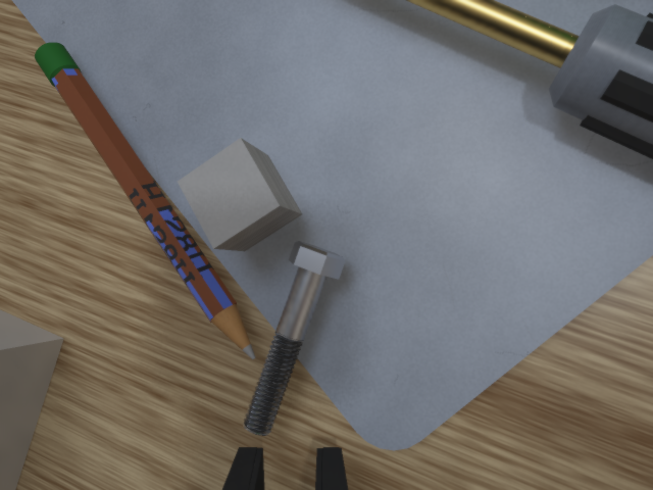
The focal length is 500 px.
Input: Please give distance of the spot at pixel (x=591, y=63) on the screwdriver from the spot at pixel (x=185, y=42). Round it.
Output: 0.11m
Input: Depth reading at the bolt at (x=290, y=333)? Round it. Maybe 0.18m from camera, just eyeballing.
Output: 0.13m
